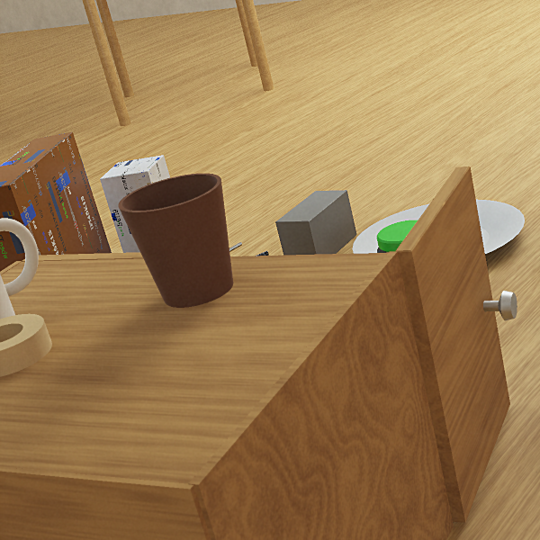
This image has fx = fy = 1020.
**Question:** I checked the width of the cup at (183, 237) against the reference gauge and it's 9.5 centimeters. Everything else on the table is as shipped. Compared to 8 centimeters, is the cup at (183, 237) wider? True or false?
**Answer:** True.

